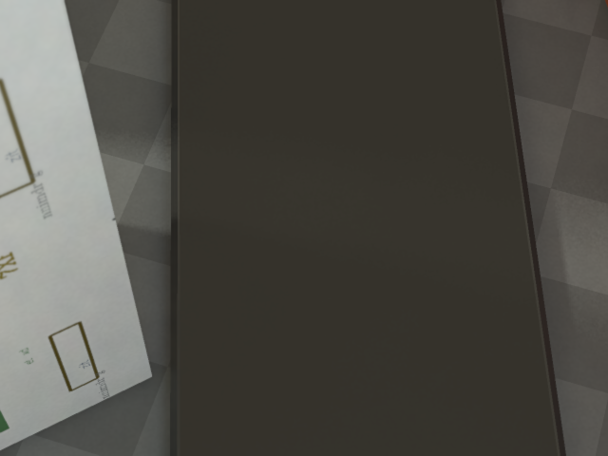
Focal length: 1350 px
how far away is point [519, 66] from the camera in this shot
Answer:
About 312 mm
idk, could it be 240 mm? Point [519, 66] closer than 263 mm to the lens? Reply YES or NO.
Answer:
NO
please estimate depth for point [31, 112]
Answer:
About 182 mm
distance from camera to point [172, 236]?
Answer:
About 282 mm
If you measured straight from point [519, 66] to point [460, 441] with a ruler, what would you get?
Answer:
About 96 mm
